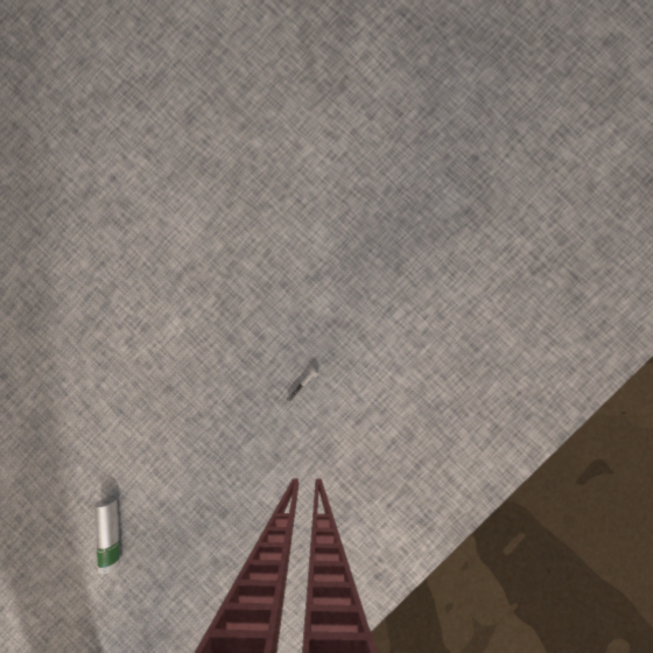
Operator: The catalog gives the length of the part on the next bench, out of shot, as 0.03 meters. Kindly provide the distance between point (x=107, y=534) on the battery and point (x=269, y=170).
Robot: About 0.39 meters.
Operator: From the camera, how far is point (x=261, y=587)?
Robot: About 0.09 meters.
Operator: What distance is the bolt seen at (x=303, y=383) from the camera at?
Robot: About 0.29 meters.
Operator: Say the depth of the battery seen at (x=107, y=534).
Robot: About 0.29 meters.
